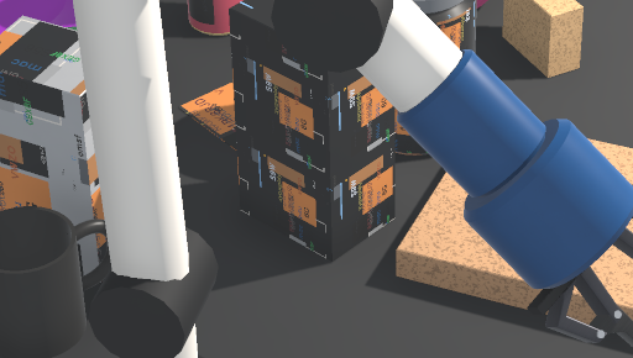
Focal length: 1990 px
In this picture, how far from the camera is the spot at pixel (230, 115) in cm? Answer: ~157.5 cm
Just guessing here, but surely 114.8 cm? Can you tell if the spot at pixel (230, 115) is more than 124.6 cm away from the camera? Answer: yep
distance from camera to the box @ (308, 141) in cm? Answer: ~137.8 cm
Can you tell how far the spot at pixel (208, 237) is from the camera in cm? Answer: ~145.1 cm
